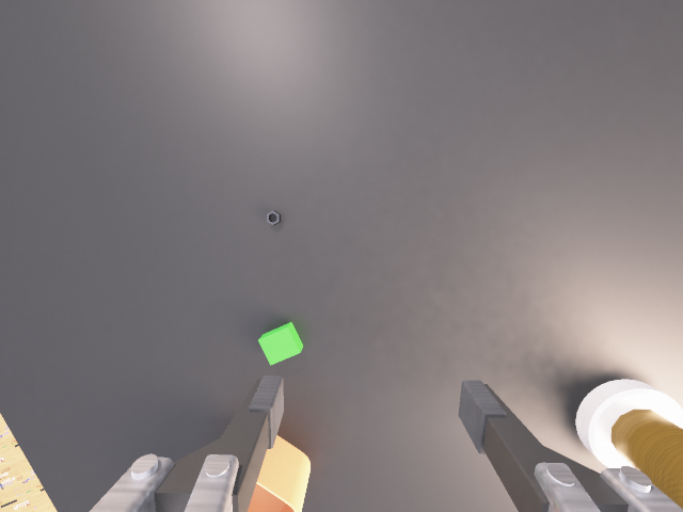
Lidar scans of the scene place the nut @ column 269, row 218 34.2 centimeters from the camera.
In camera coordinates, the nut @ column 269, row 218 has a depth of 34.2 centimeters.
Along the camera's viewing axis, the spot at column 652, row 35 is 29.8 centimeters out.
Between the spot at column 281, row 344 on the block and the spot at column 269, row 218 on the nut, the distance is 14.8 centimeters.
